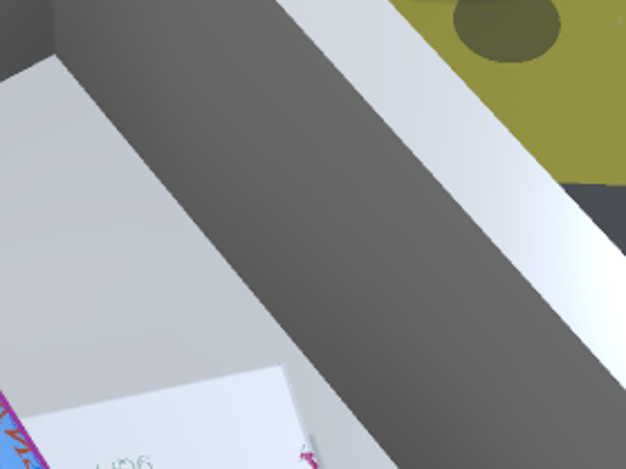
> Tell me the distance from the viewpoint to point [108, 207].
43.6 centimetres
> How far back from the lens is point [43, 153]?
44.2 centimetres
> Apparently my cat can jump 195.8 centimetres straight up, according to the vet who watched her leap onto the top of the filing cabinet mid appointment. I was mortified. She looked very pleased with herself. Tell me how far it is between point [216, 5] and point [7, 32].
6.4 centimetres
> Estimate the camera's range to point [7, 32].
44 centimetres
